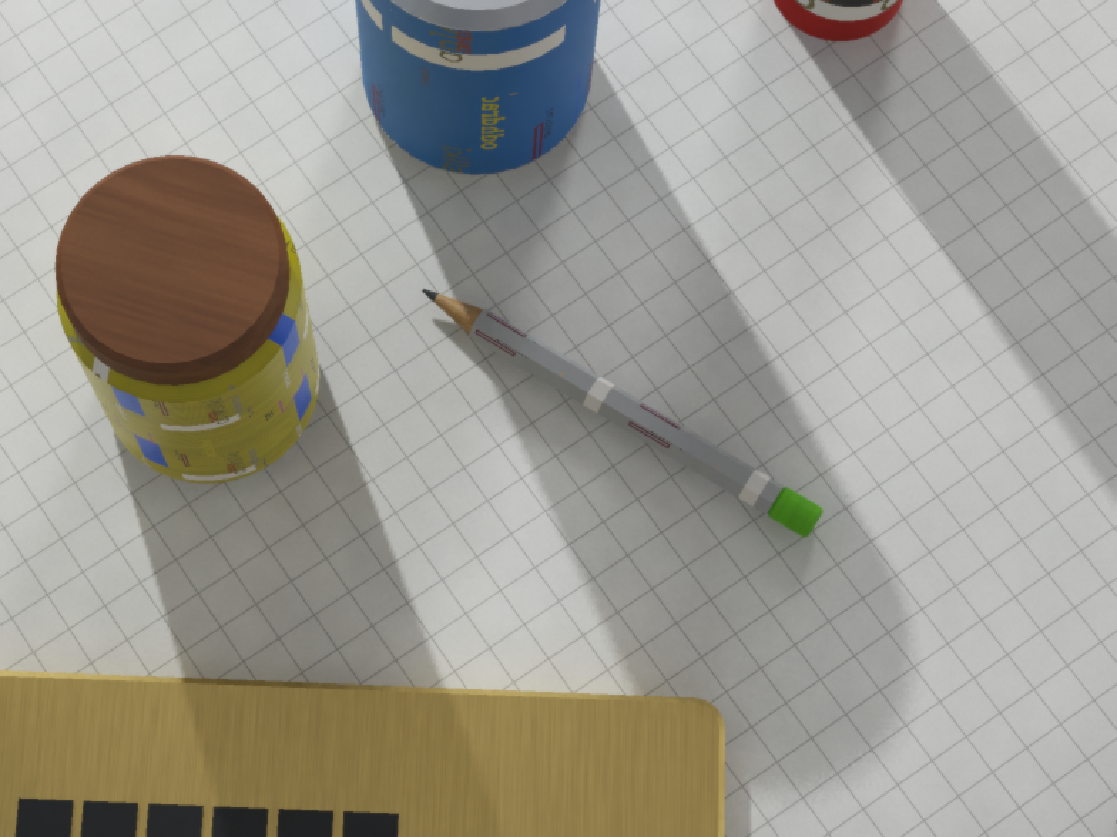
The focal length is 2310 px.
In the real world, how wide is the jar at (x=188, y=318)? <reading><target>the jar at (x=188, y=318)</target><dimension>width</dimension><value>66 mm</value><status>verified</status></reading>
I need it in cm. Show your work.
Physical size ≈ 6.6 cm (from the question)
So the width is 6.6 cm.
